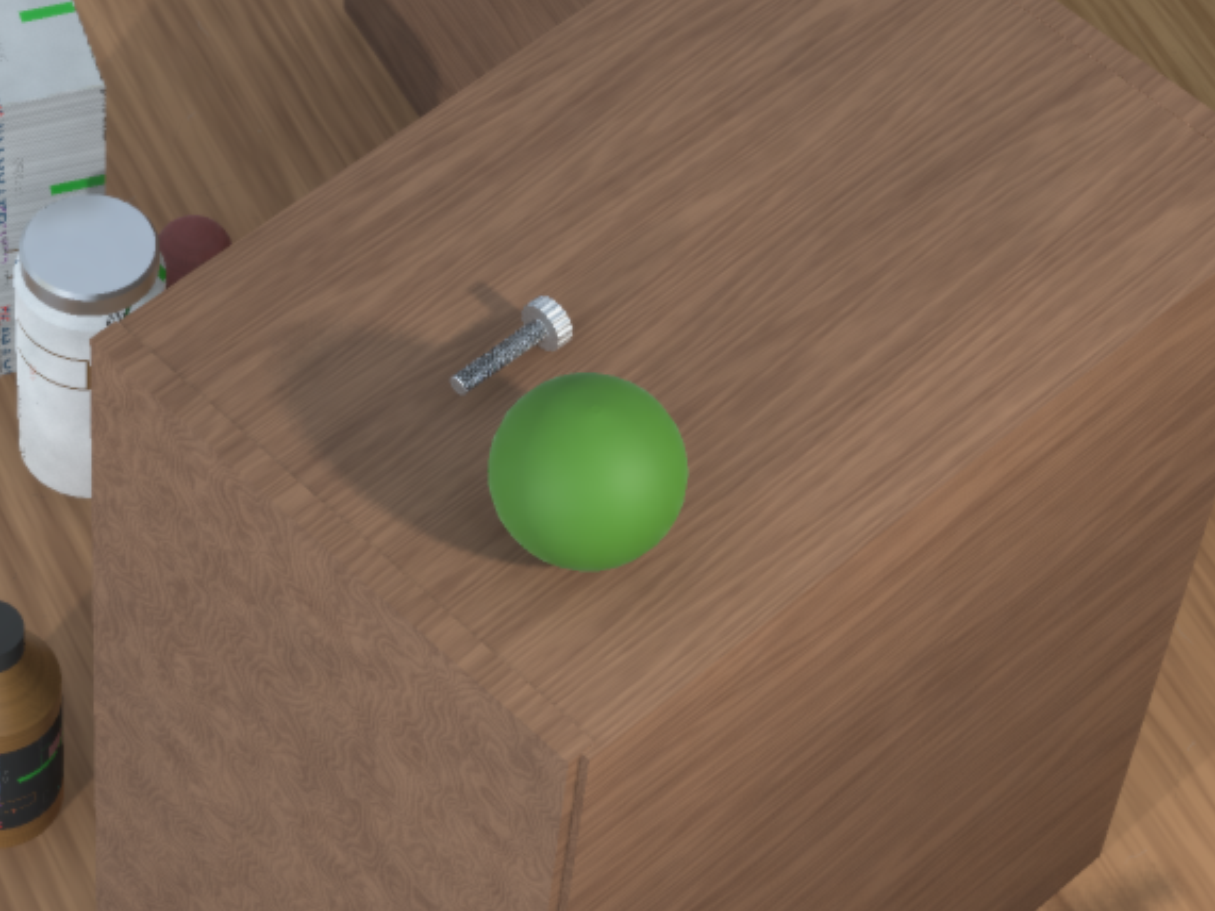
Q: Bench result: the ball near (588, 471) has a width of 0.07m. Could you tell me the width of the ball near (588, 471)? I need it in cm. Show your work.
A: Actual span ≈ 7.0 cm (your figure)
Answer: 7.0 cm
